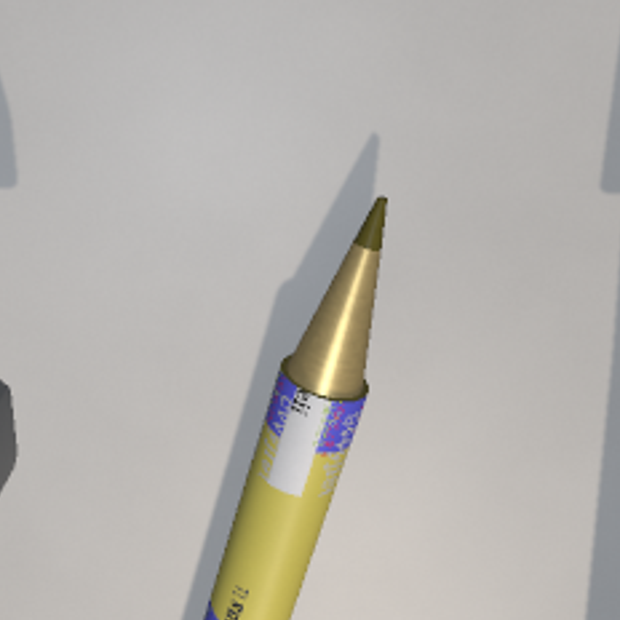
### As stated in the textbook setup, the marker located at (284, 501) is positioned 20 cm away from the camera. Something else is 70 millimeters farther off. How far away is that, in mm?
That comes to 270 millimeters.

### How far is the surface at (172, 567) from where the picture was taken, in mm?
It's 235 millimeters away.

